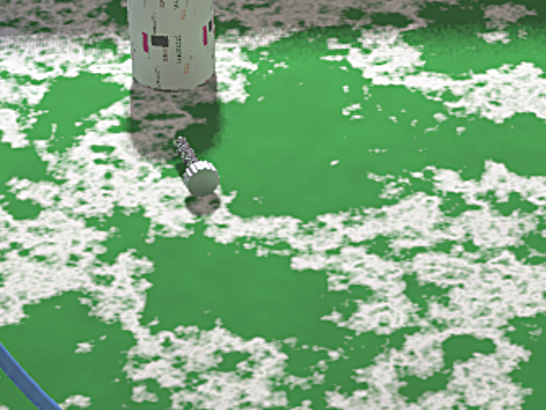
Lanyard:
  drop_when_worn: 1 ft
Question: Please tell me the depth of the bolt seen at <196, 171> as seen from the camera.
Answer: 9 ft

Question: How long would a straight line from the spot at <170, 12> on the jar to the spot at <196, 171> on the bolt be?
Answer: 0.6 ft

